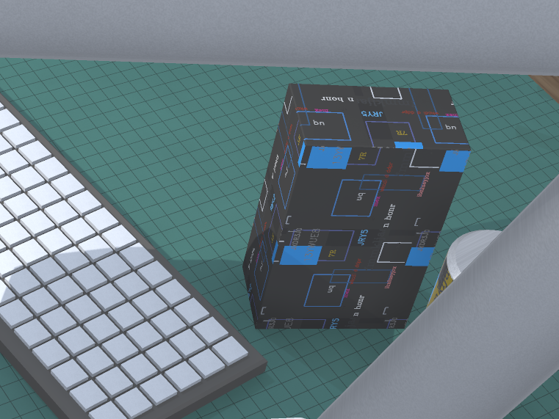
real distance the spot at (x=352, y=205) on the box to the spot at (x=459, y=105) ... 30.6 cm
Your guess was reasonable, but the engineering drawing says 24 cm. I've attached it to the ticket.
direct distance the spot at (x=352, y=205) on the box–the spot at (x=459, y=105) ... 24 cm
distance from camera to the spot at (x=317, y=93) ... 71.2 cm
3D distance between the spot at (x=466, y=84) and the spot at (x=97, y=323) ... 32.8 cm
